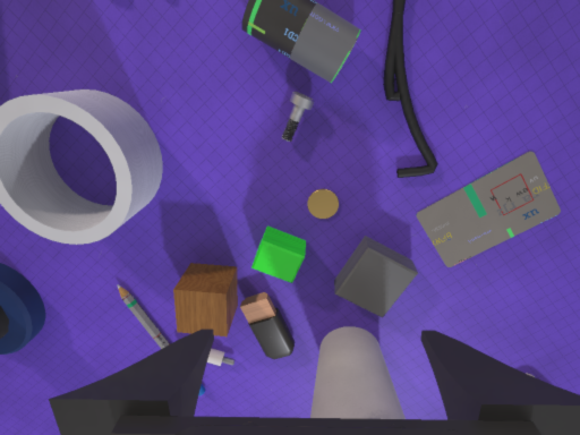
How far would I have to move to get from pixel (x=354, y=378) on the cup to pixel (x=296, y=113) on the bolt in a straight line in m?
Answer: Approximately 0.183 m.
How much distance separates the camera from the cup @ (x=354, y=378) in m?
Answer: Approximately 0.253 m.
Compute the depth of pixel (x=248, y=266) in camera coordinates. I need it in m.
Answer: Approximately 0.297 m.
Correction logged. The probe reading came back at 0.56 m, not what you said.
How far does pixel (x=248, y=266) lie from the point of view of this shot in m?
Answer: 0.56 m.
